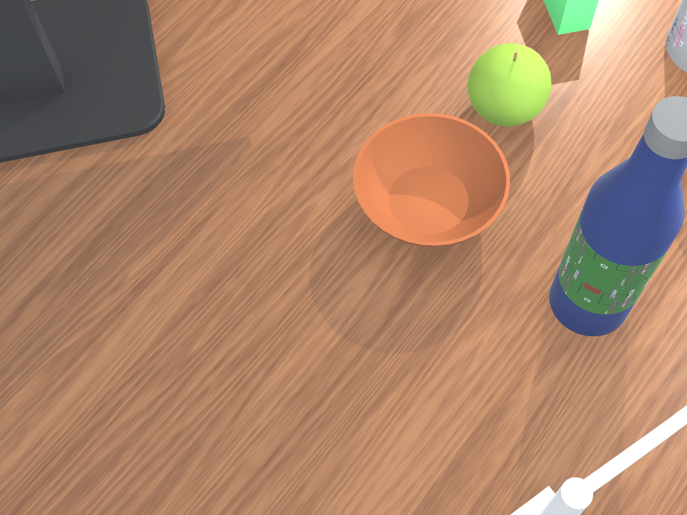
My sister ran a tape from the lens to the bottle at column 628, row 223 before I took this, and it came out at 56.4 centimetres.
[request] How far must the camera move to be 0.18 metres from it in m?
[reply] That would be 0.384 metres.
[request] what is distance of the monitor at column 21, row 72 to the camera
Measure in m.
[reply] It's 0.771 metres away.
